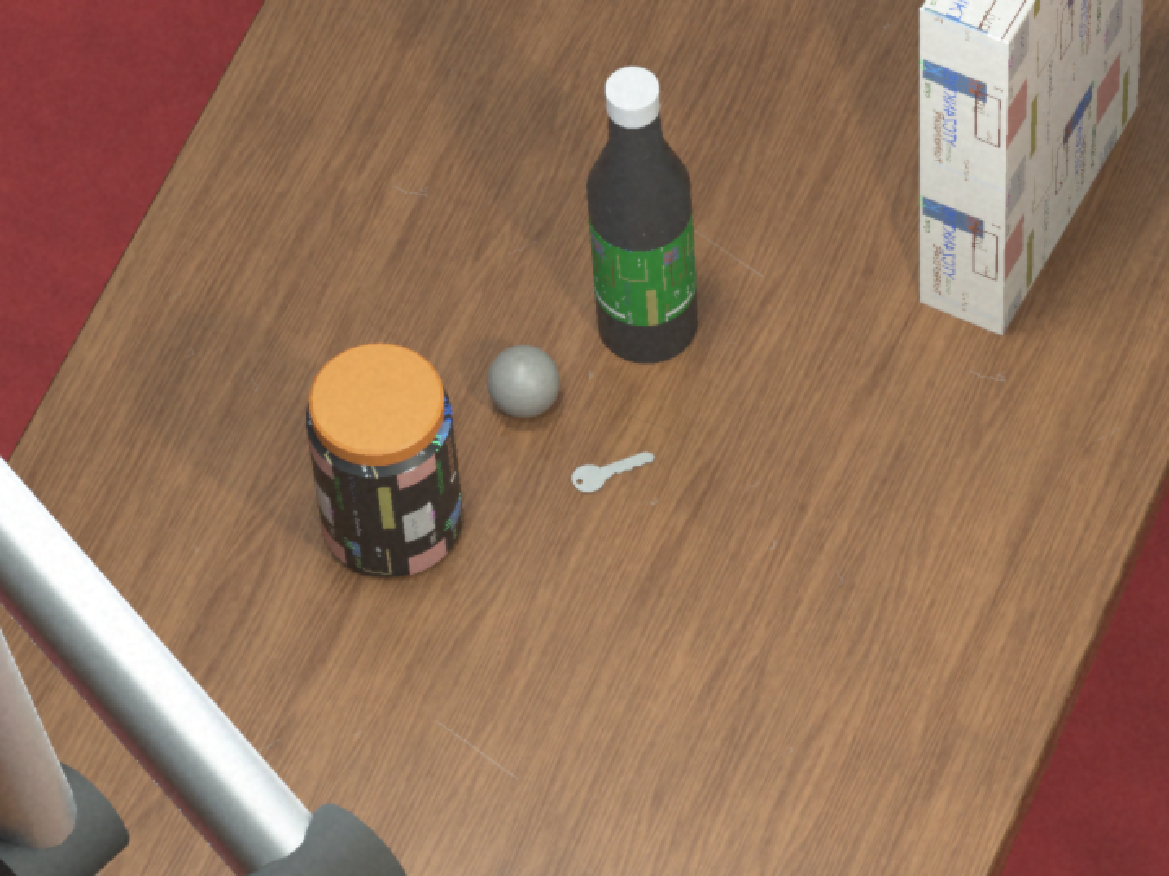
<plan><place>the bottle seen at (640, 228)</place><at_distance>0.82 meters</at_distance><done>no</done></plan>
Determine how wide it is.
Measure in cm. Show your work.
Distance from the camera: about 346.4 cm
Edges: (590, 219), (691, 212)
Size in pixels = sqrt((691 - 590)^2 + (219 - 212)^2) = 101 px
Focal length: about 6050 px
Physical size = distance from the camera * size in pixels / focal length = 346.4 * 101 / 6050 = 5.8 cm
